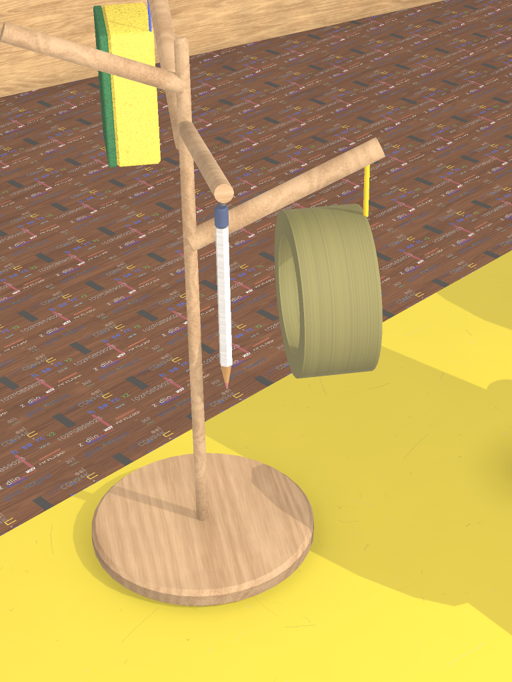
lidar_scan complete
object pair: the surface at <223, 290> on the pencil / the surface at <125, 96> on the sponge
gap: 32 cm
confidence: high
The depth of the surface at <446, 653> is 89.1 cm.
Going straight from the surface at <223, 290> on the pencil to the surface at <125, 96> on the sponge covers 32 cm.
